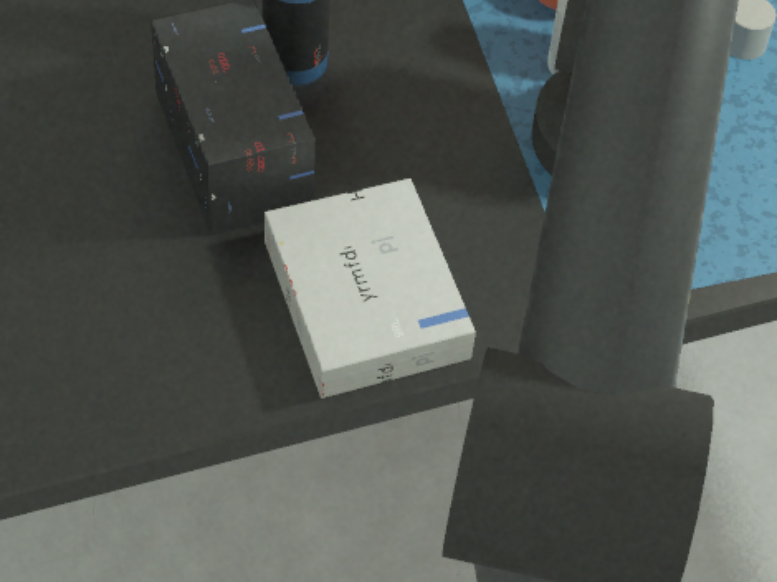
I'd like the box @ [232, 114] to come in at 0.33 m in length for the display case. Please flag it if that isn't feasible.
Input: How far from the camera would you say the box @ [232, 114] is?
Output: about 1.21 m
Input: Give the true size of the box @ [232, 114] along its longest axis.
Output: about 0.14 m
